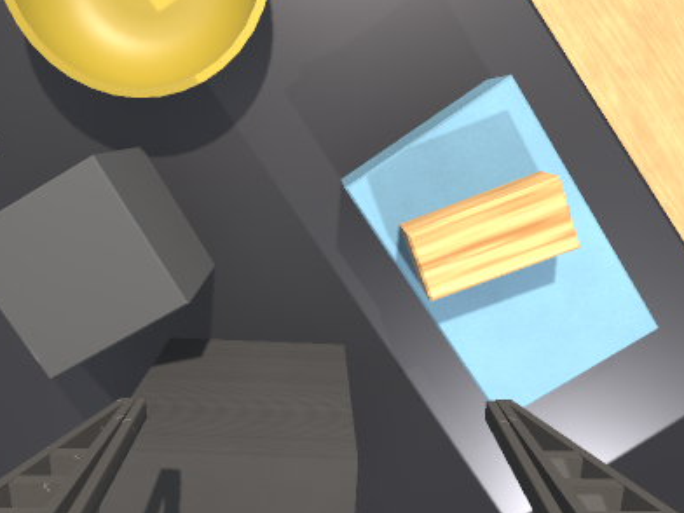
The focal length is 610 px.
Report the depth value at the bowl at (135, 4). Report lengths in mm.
215 millimetres.
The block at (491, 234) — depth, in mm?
193 millimetres.
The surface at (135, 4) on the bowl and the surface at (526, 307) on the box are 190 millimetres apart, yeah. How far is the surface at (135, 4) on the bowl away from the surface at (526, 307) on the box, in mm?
190 millimetres.
